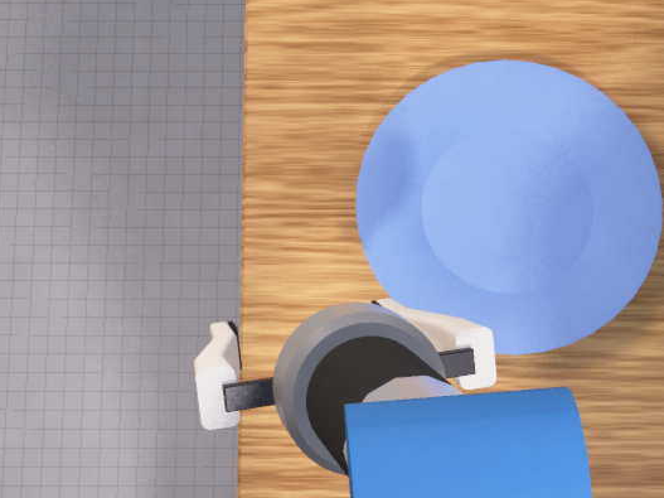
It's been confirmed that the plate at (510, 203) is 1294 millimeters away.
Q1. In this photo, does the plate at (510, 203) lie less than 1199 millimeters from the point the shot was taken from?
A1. no

